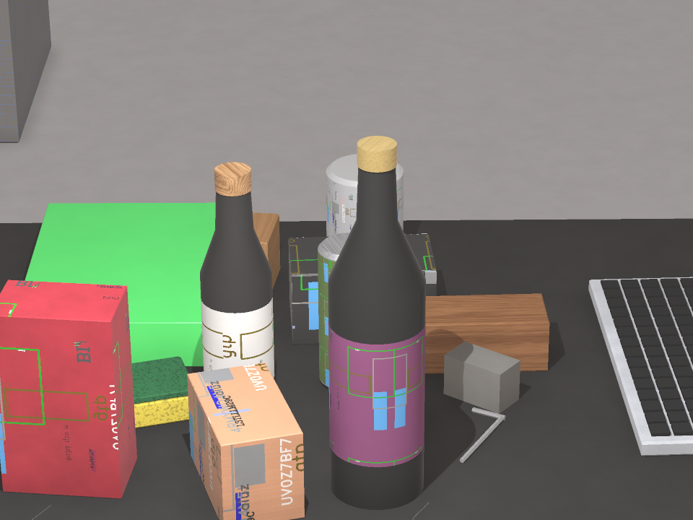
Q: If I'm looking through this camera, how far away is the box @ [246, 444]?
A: Close to 1.66m.
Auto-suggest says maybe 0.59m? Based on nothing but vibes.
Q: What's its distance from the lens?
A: 1.66m or so.
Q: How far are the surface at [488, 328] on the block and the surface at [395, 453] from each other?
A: It comes to 0.24m.
